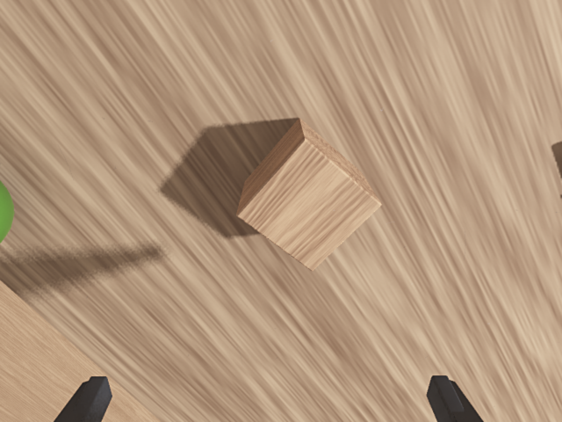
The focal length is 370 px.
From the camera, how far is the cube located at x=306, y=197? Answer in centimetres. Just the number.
17.1
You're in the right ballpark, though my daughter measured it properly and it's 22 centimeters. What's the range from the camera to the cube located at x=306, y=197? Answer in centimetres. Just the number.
22
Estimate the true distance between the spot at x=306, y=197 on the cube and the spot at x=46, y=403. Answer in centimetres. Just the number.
227.5
